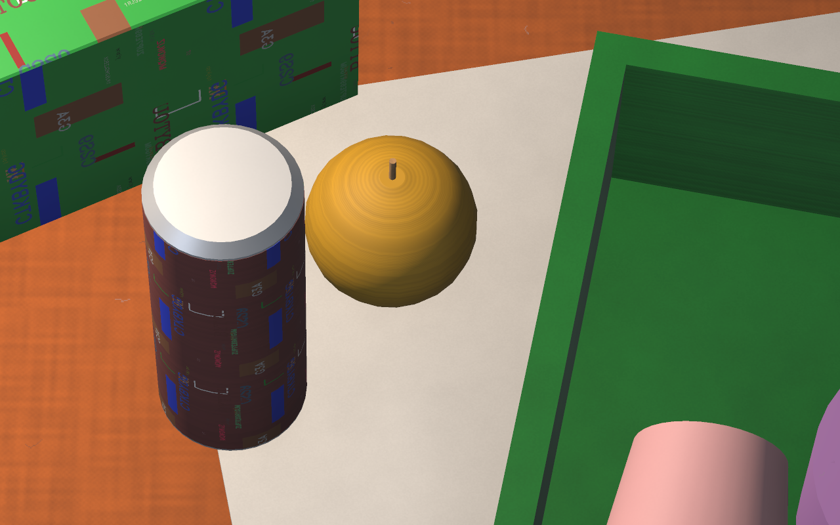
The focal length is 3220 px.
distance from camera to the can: 41.3 in
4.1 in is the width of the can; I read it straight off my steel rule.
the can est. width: 4.1 in
